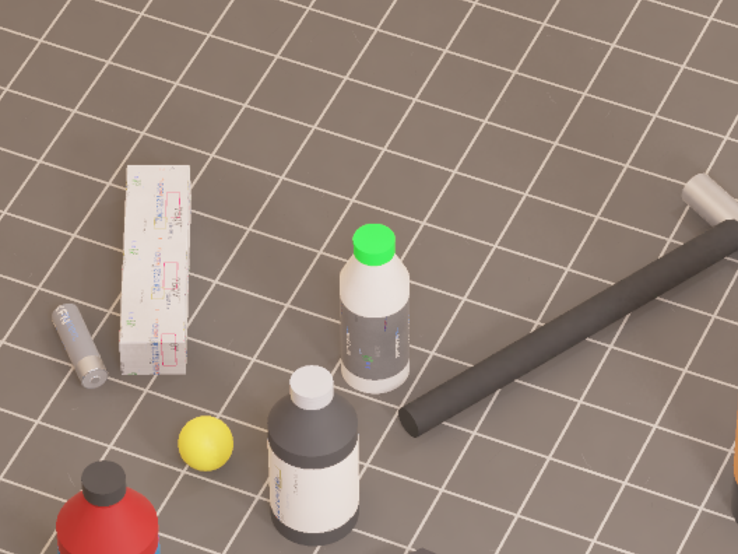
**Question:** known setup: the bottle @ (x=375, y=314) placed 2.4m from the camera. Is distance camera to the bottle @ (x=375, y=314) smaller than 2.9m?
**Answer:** yes

